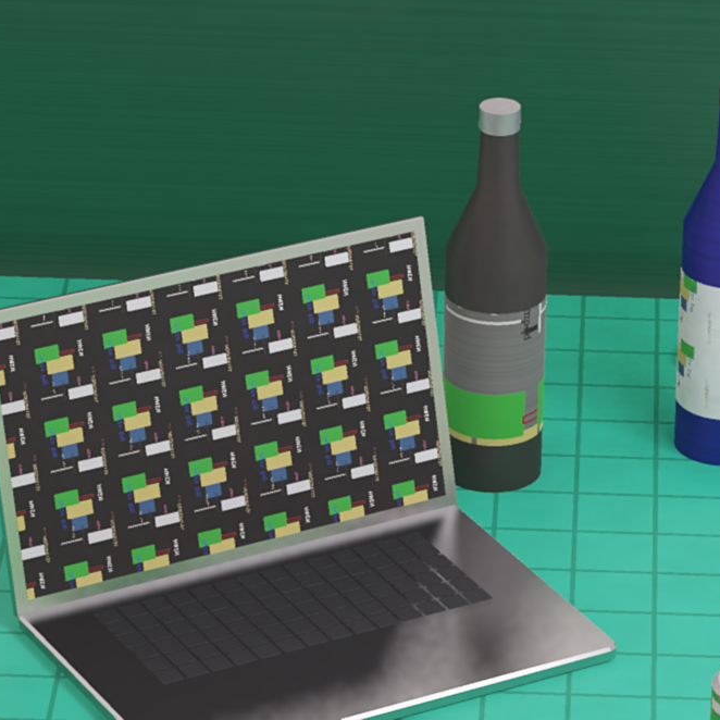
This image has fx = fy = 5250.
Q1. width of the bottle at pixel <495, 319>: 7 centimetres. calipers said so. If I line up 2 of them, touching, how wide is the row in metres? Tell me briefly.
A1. Going by the figure you gave, it's 0.14 metres.

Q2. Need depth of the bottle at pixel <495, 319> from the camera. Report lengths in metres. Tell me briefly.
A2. The z-distance from the camera to the bottle at pixel <495, 319> is 3.66 metres.

